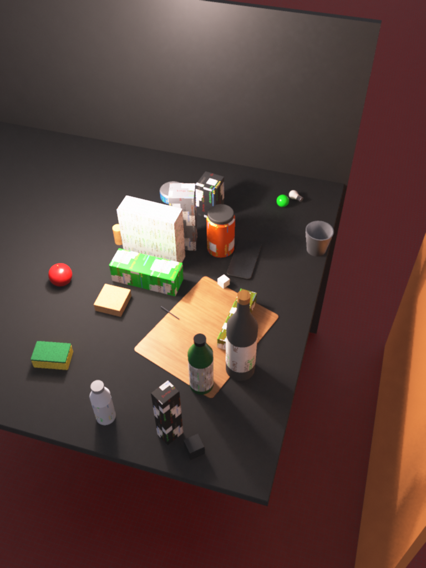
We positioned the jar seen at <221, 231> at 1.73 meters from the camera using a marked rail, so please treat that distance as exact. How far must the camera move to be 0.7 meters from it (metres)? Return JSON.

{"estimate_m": 1.03}

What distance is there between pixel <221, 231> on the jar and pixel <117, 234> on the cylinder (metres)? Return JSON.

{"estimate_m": 0.32}

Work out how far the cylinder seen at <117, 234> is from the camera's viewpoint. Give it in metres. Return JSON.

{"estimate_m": 1.83}

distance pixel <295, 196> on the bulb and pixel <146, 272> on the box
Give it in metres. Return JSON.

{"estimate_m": 0.59}

